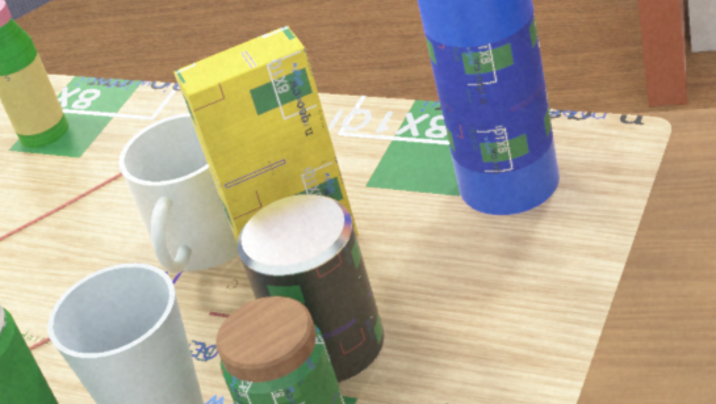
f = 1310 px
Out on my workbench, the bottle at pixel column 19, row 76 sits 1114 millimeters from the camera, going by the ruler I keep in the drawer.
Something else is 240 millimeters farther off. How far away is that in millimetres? 1354 millimeters.
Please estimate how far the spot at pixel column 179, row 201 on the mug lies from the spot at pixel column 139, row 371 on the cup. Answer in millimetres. 185 millimeters.
